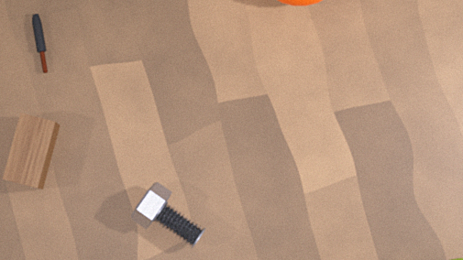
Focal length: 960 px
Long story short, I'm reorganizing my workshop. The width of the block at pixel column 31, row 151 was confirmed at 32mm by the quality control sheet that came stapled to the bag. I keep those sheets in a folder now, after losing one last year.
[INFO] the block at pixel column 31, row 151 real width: 32mm.
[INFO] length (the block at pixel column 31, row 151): 54mm.
